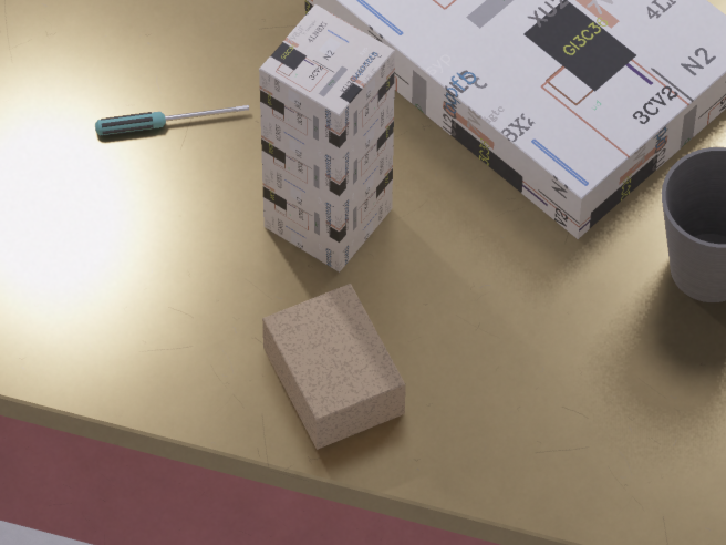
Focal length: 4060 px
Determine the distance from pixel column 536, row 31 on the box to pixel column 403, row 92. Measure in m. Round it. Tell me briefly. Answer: Straight-line distance, pixel column 536, row 31 on the box to pixel column 403, row 92: 0.1 m.
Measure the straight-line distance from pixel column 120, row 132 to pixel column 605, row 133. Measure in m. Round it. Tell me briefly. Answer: Straight-line distance, pixel column 120, row 132 to pixel column 605, row 133: 0.4 m.
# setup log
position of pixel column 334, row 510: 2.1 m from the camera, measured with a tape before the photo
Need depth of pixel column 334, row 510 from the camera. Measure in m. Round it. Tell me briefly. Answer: The camera is separated from pixel column 334, row 510 by 2.1 m.
